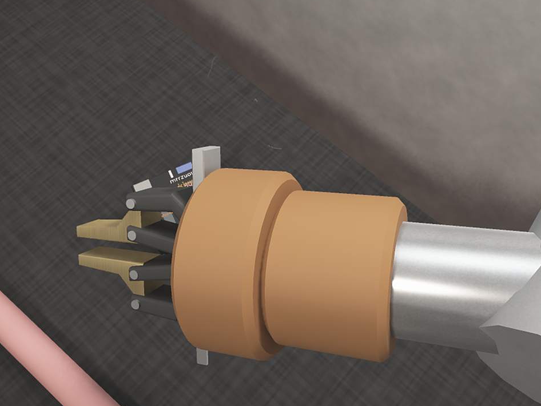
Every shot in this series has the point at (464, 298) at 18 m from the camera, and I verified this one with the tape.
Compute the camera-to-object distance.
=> It looks closer to 18.5 centimetres, so I'd double-check that 18 m.
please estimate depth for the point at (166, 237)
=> 24 centimetres
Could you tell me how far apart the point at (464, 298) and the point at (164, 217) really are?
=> 26 centimetres
